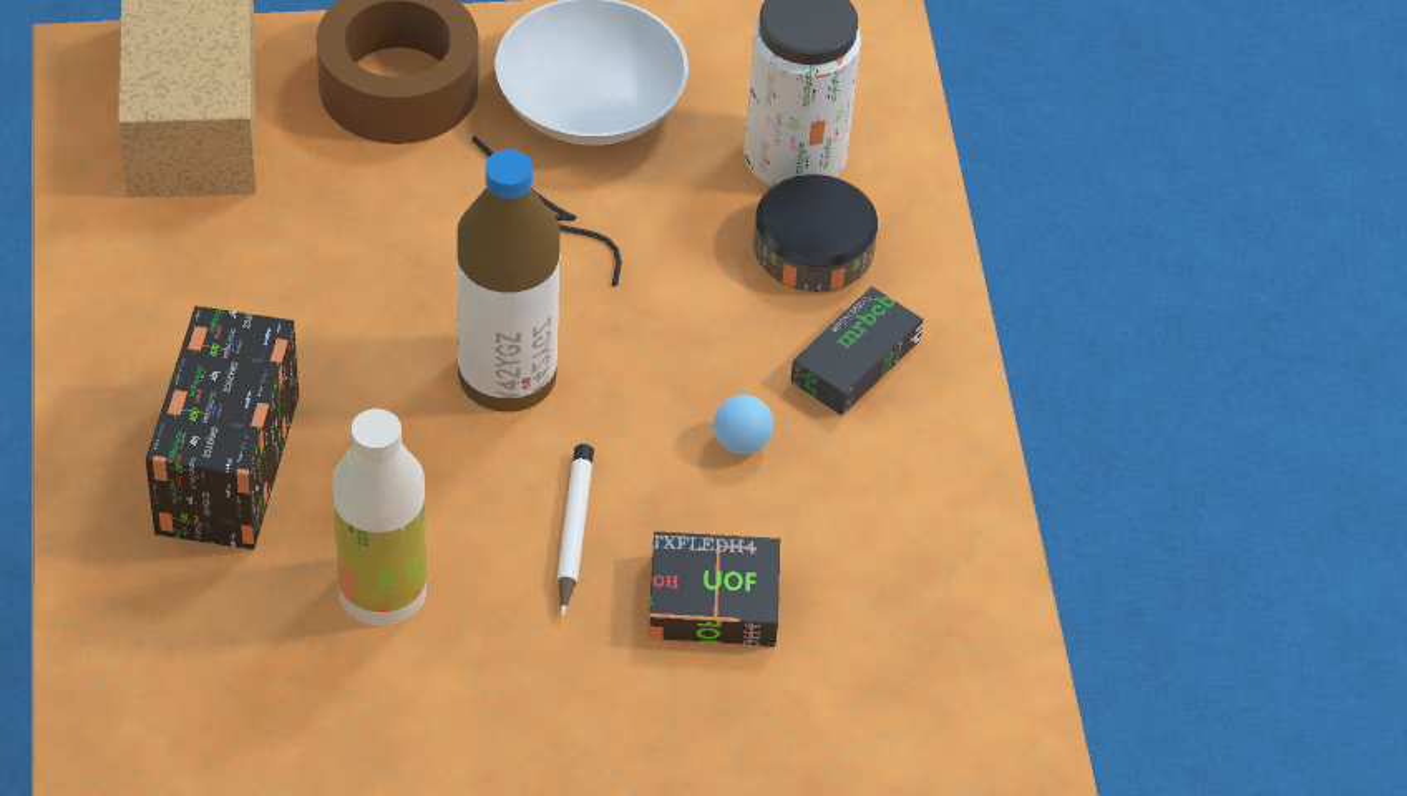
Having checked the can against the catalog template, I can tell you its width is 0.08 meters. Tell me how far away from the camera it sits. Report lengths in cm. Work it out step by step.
Real size ≈ 8.0 cm (as stated)
Opposite edges: (754, 232), (876, 232)
Size in the image = 876 − 754 = 122 px
Focal length ≈ 3520 px
Distance from the camera = focal length × real size ÷ size in the image = 3520 × 8.0 ÷ 122 = 230.8 cm
